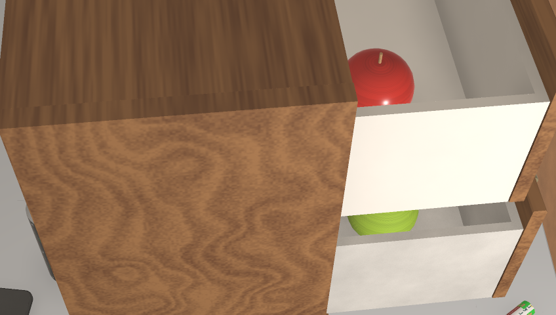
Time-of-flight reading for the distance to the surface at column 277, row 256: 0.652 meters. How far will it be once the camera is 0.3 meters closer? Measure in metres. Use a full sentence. It works out to 0.352 meters.
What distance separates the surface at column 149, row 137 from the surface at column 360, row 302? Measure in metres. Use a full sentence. Measured in 3D, the distance from the surface at column 149, row 137 to the surface at column 360, row 302 is 0.338 meters.
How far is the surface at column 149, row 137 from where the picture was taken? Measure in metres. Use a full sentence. The distance from the camera to the surface at column 149, row 137 is 0.519 meters.
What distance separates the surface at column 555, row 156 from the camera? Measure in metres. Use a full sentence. Measured from the camera, the surface at column 555, row 156 is 1.512 meters away.
